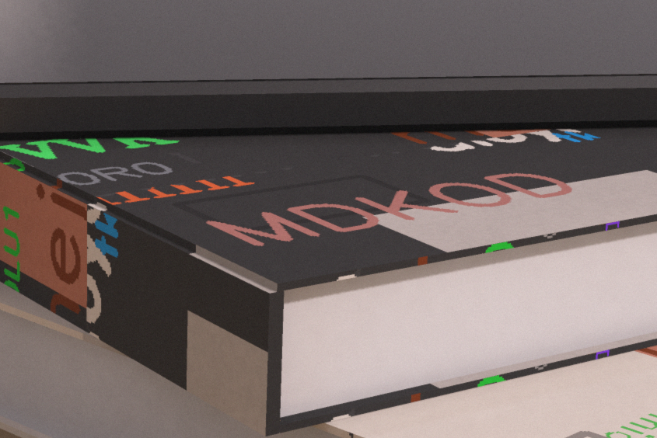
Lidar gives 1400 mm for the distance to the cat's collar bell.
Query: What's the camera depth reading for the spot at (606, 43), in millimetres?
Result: About 337 mm from the camera.
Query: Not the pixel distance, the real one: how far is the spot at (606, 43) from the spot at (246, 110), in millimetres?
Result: Estimated: 69 mm.
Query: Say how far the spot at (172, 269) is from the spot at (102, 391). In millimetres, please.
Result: They're about 30 mm apart.
